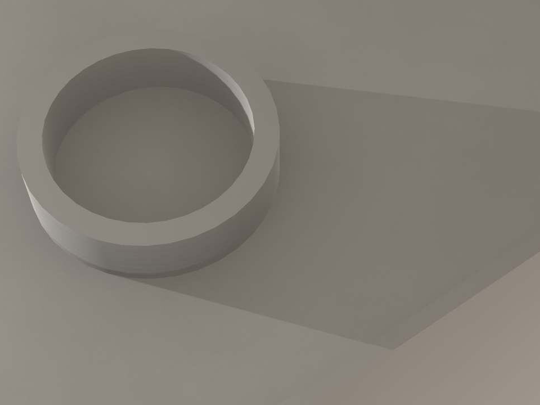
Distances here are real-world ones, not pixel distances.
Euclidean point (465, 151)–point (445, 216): 0.03 m
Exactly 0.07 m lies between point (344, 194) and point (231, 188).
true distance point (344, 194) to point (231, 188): 0.07 m
